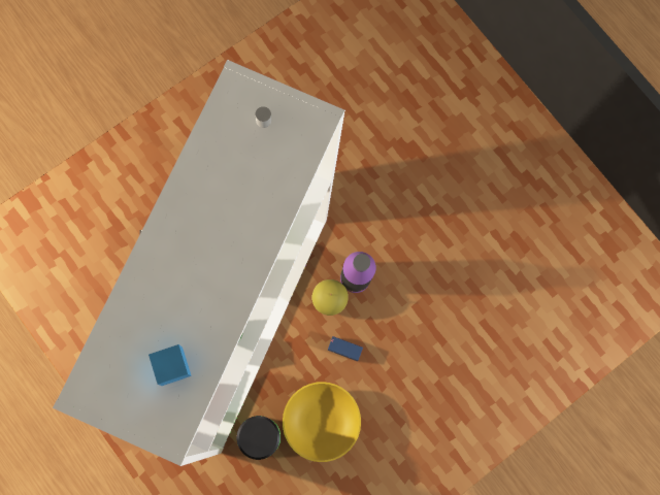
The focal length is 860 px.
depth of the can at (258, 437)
It's roughly 147.6 centimeters from the lens.
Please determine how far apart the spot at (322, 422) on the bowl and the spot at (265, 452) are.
15.5 centimeters or so.
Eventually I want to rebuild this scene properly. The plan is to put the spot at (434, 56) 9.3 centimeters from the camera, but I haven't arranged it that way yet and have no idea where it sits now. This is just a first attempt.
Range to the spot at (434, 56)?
I'd estimate 175.5 centimeters.
